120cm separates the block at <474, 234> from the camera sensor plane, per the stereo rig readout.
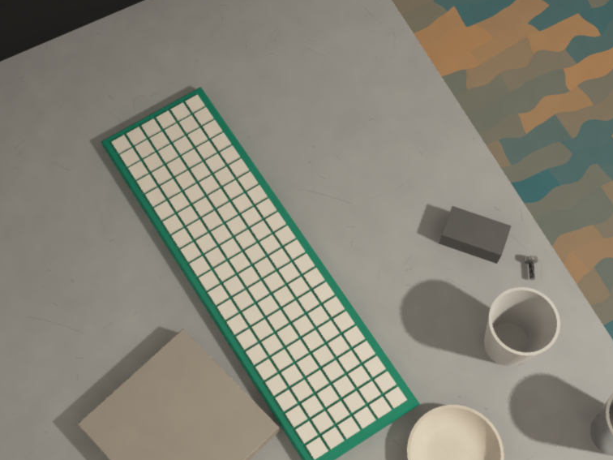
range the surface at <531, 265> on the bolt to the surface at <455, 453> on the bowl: 25.3cm.
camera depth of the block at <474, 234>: 120cm.
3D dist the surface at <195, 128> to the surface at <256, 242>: 17.9cm.
